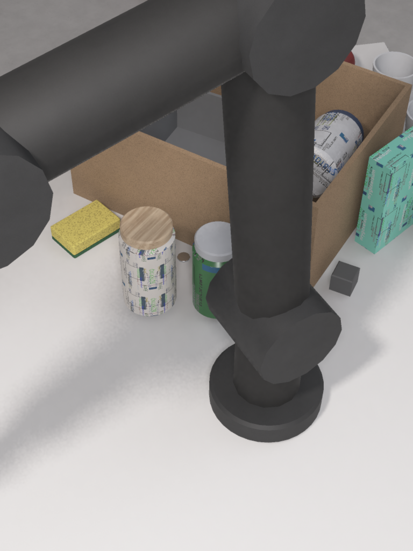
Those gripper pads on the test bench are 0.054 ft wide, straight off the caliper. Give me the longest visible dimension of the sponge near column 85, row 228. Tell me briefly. About 0.3 ft.
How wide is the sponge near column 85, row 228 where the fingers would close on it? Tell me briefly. Just about 0.2 ft.
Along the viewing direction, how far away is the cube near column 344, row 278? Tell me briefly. I'd estimate 4.3 ft.
